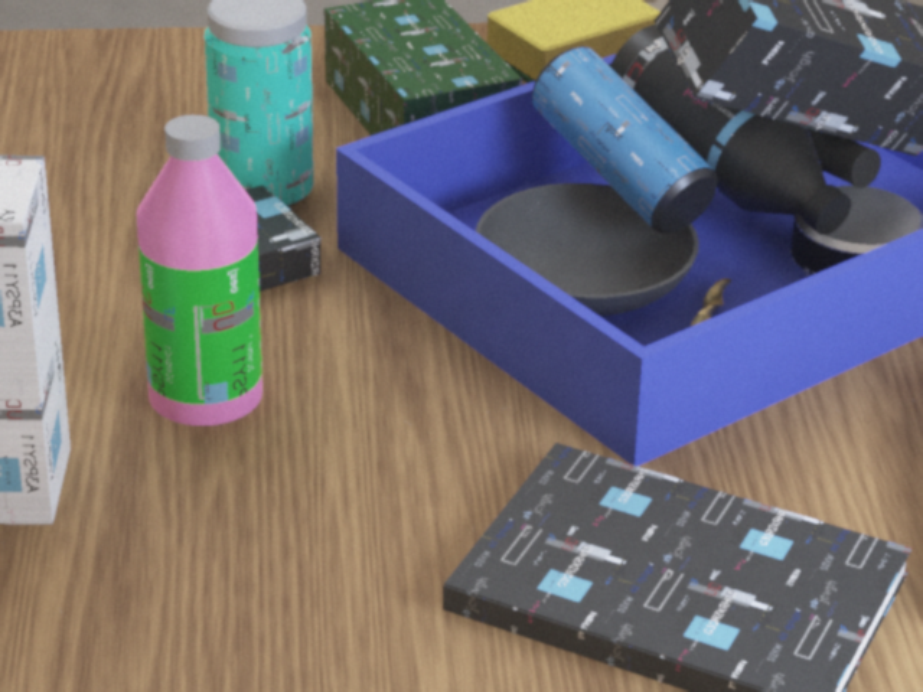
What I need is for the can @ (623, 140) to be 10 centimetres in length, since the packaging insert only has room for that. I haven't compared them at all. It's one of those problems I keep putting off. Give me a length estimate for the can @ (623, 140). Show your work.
Depth: about 150.1 cm
Edges: (547, 64), (699, 216)
Size in the image = sqrt((699 - 547)^2 + (216 - 64)^2) = 215 px
Focal length: about 2340 px
Physical size = depth * size in the image / focal length = 150.1 * 215 / 2340 = 13.8 cm
